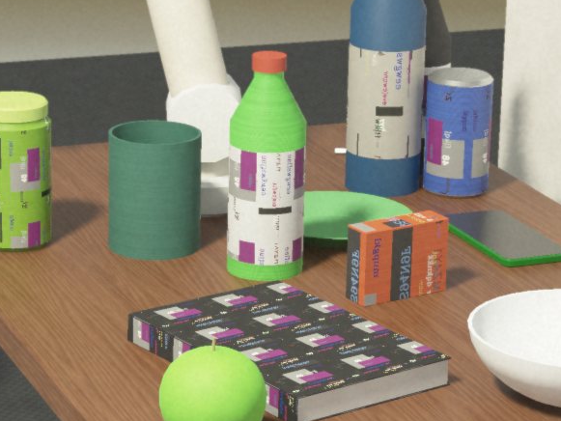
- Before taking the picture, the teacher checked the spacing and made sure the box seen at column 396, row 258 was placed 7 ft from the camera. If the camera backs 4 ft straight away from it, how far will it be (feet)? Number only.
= 11
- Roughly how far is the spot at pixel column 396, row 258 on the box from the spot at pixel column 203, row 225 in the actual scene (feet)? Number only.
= 1
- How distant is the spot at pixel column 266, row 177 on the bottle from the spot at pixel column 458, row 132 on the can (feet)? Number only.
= 1
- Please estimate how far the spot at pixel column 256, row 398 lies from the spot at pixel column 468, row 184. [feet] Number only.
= 2
